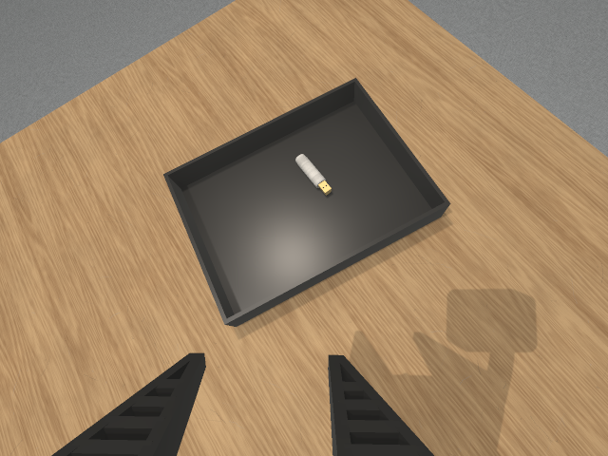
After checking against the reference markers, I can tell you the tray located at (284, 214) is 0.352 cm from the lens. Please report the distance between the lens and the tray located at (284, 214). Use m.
Roughly 0.352 metres. The 0.352 cm figure must have the wrong number or unit.
